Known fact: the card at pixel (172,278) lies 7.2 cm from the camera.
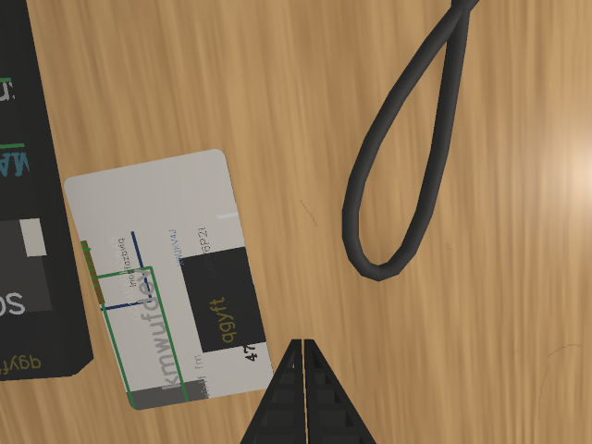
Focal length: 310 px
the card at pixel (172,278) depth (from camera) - 7.2 cm.
